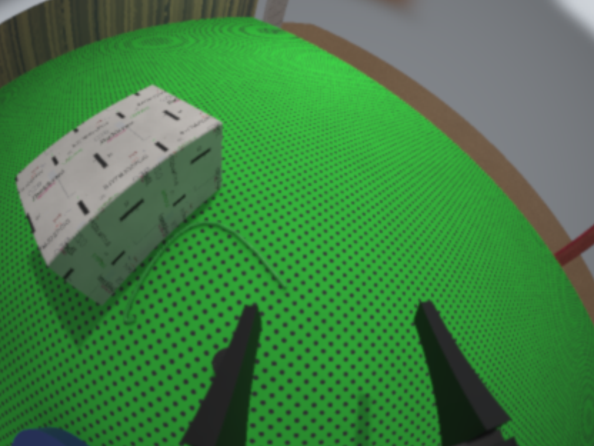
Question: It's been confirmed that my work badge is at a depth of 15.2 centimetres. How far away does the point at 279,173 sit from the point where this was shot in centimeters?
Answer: Approximately 25.4 centimetres

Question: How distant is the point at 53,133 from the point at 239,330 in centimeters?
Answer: Approximately 38 centimetres

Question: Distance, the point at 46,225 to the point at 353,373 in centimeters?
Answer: Approximately 22.8 centimetres

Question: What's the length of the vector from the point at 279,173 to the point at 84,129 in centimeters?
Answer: Approximately 19.2 centimetres

